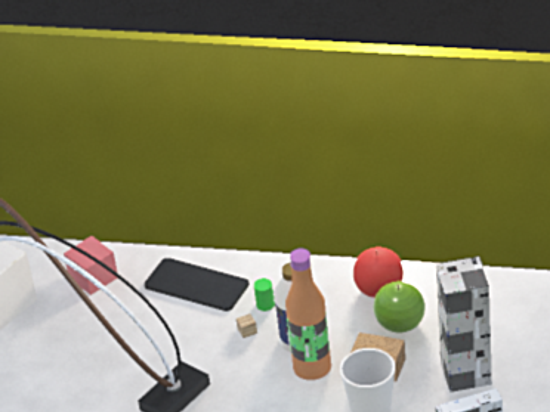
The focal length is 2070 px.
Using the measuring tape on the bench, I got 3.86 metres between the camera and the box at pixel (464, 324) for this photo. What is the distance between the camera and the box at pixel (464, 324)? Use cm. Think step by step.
Distance ~ 386.0 cm (given)
Answer: 386.0 cm
